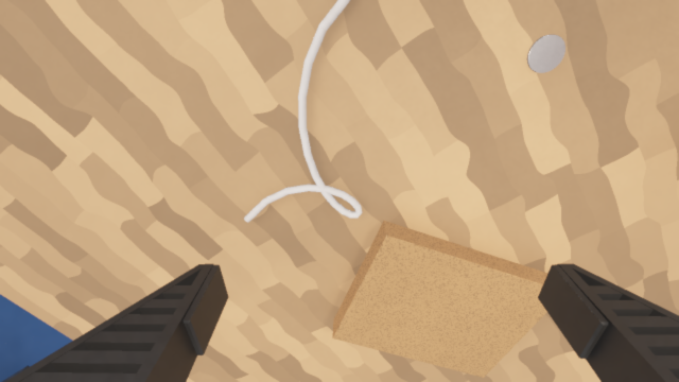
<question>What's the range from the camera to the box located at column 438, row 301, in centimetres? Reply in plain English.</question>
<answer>Approximately 27 cm.</answer>
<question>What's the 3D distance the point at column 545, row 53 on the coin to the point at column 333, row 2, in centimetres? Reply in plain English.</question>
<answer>About 14.2 cm, straight-line.</answer>
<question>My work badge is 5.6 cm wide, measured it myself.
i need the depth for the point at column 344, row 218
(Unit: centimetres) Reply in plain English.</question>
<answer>Depth: 26 cm.</answer>
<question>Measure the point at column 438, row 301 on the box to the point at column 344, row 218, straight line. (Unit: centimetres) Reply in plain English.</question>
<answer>Approximately 11.5 cm.</answer>
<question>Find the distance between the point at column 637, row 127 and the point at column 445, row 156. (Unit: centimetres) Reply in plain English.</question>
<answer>My estimate is 13.7 cm.</answer>
